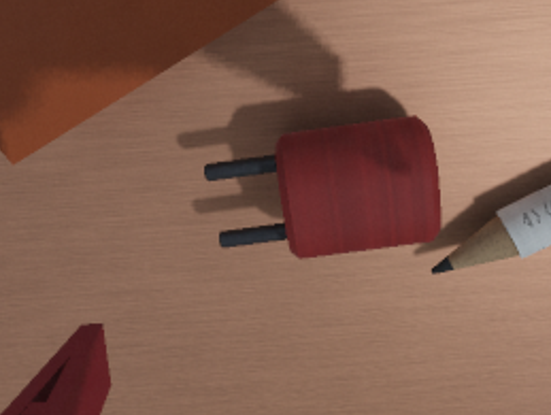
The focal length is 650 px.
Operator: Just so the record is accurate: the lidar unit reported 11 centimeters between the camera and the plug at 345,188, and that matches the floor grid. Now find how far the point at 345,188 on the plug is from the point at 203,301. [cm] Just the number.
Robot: 5
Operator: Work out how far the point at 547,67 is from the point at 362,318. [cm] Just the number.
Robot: 6.6
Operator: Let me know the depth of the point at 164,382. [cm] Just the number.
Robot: 15.4
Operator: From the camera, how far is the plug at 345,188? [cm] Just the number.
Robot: 11
